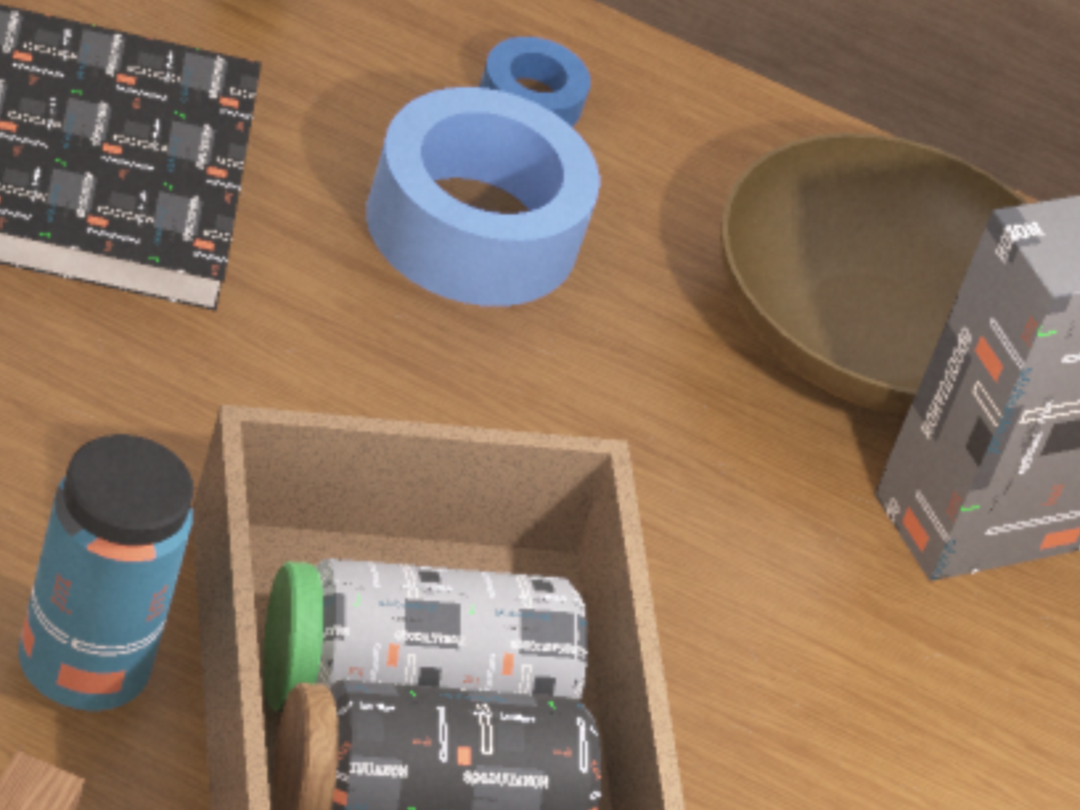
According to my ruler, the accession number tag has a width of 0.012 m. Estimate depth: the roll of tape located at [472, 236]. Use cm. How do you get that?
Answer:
Physical size ≈ 11.0 cm
Endpoints: (379, 162), (583, 230)
Size in the image = √((583 - 379)² + (230 - 162)²) = 215 px
Focal length ≈ 4680 px
Distance = focal length × physical size / size in the image = 4680 × 11.0 / 215 = 239.4 cm
